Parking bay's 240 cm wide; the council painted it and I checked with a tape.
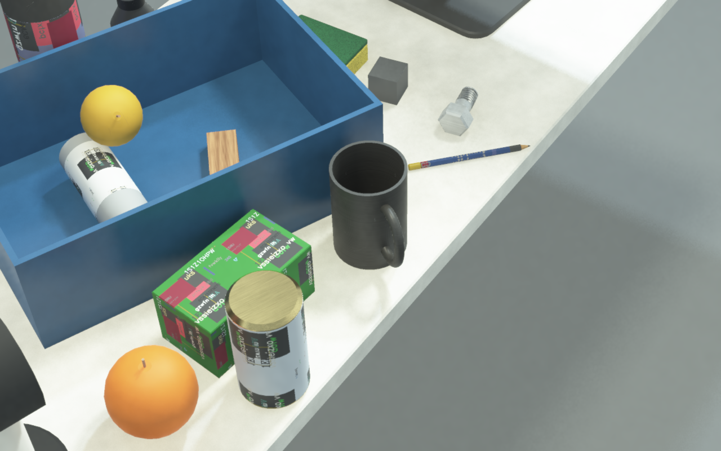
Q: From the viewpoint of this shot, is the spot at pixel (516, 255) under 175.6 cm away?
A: No
